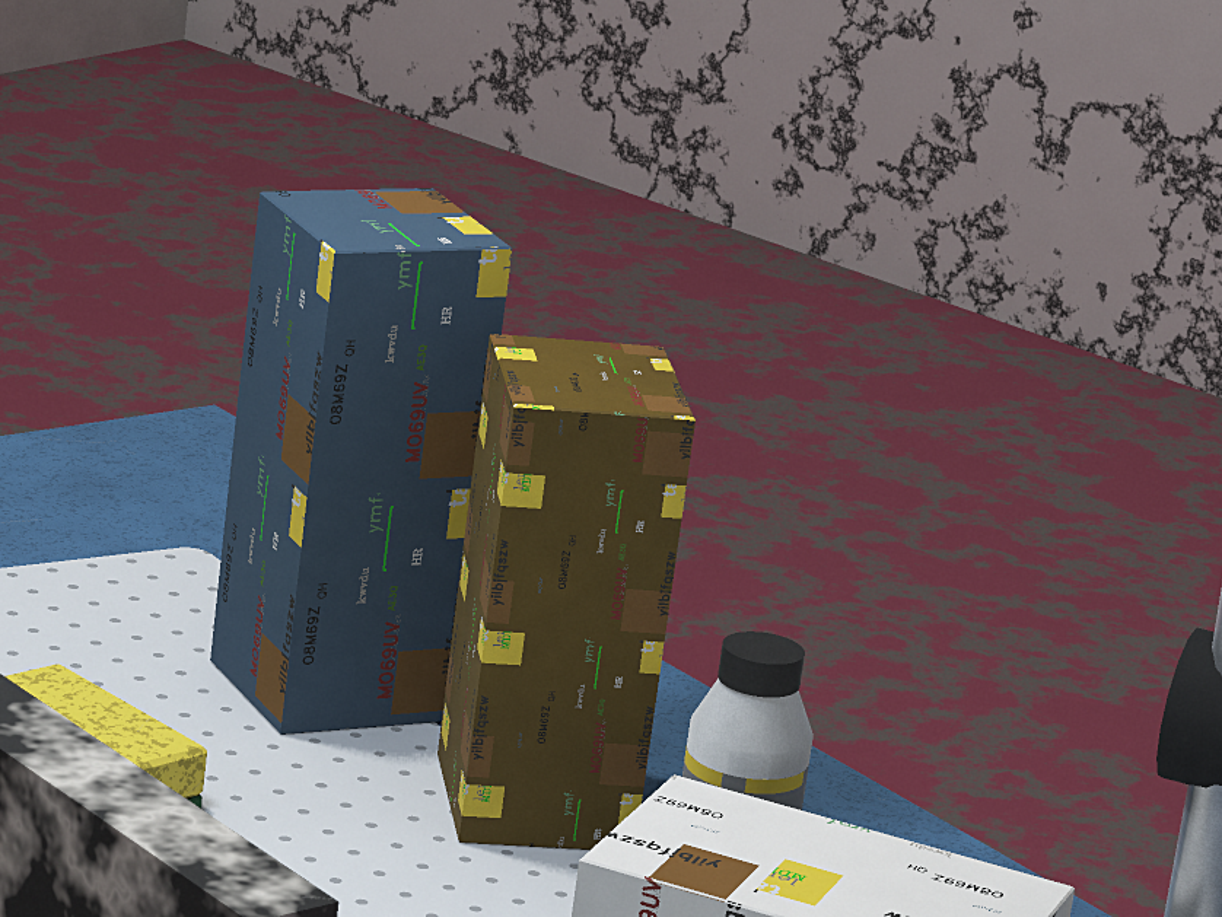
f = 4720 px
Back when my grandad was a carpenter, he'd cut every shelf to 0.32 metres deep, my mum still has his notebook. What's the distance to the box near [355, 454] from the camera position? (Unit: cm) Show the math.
True size ~ 9.8 cm
Endpoints: (234, 448), (471, 473)
Size in the image = sqrt((471 - 234)**2 + (473 - 448)**2) = 238 px
Distance = focal length * true size / size in the image = 4720 * 9.8 / 238 = 194.4 cm
